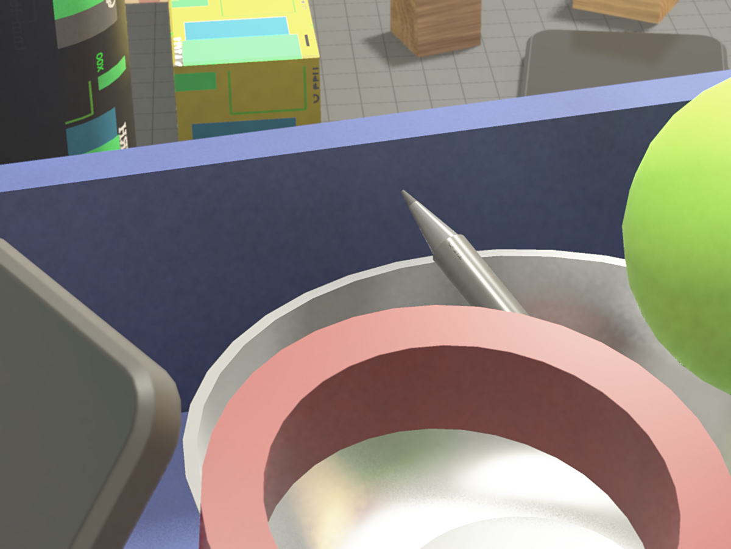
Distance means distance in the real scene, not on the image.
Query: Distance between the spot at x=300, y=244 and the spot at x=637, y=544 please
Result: About 113 mm.
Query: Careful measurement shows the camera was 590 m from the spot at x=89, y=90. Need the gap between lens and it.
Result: It looks closer to 588 mm, so I'd double-check that 590 m.
